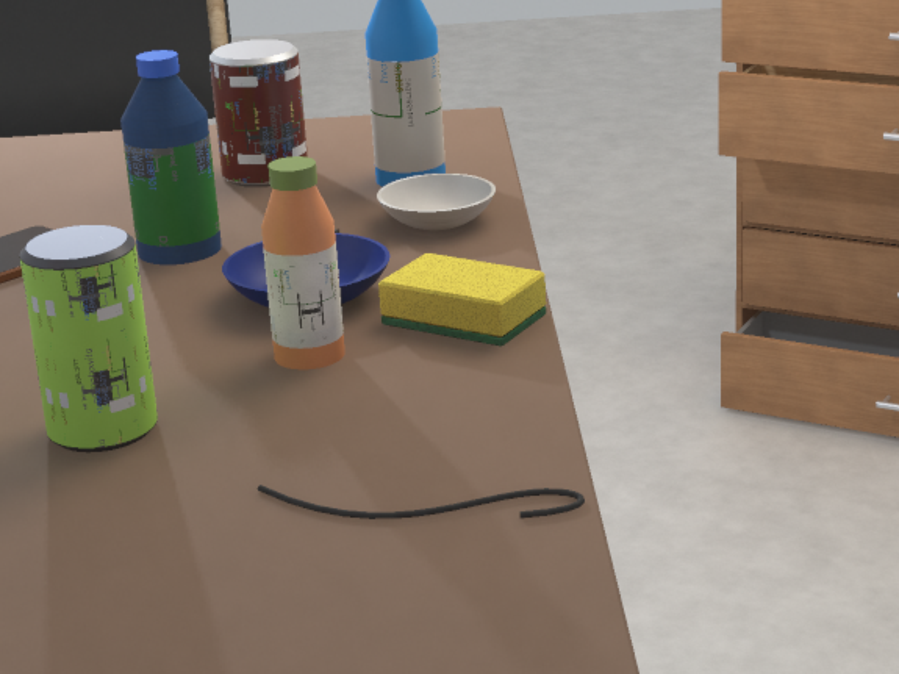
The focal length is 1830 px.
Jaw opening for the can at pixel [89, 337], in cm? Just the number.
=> 6.5
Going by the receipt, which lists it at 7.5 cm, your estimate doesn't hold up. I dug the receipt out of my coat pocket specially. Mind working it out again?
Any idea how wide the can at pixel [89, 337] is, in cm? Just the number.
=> 7.5
